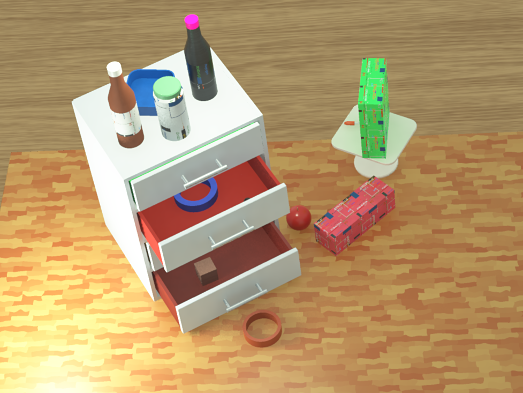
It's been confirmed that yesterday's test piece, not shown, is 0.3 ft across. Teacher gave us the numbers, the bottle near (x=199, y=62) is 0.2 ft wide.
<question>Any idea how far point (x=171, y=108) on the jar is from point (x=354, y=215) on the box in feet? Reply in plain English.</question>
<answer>Between point (x=171, y=108) on the jar and point (x=354, y=215) on the box, the distance is 2.2 ft.</answer>
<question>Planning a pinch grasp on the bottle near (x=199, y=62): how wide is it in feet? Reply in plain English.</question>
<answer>The width across the bottle near (x=199, y=62) works out to 0.2 ft.</answer>
